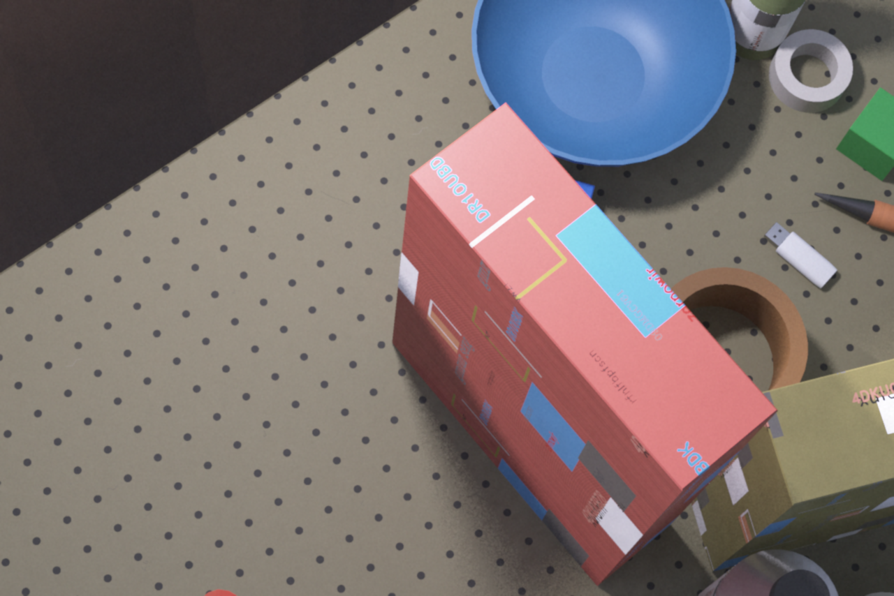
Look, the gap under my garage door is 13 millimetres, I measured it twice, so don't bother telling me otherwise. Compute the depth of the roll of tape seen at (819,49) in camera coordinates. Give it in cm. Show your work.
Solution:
Physical size ~ 5.1 cm
Edges: (776, 52), (844, 89)
Size in the image = sqrt((844 - 776)**2 + (89 - 52)**2) = 77 px
Focal length ~ 1940 px
Distance = focal length * physical size / size in the image = 1940 * 5.1 / 77 = 128.5 cm
